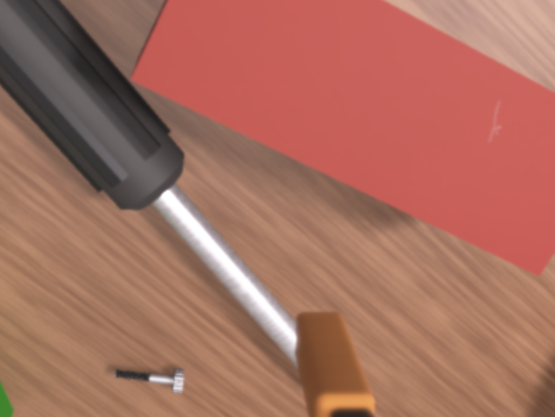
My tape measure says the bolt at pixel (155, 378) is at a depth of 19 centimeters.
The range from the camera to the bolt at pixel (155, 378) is 19 centimeters.
